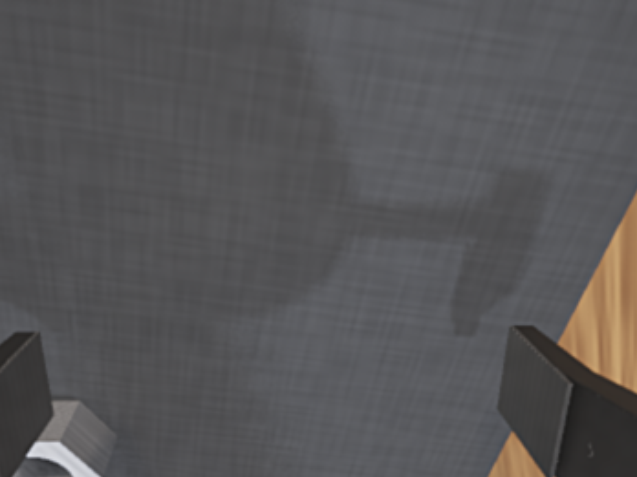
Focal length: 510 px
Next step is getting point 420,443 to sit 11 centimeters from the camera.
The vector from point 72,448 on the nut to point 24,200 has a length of 7 centimeters.
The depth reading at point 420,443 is 17 centimeters.
